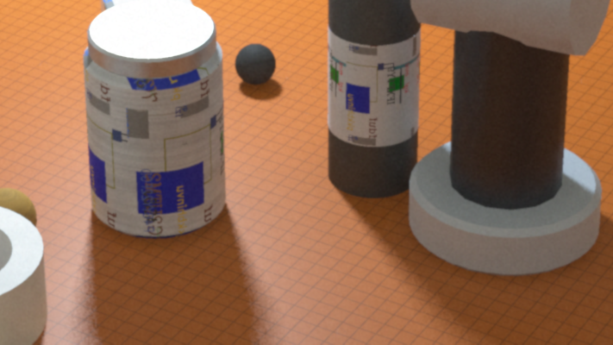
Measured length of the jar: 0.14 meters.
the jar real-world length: 0.14 meters.
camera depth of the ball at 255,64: 1.43 meters.
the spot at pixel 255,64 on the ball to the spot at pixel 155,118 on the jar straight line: 0.2 meters.
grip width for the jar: 0.08 meters.
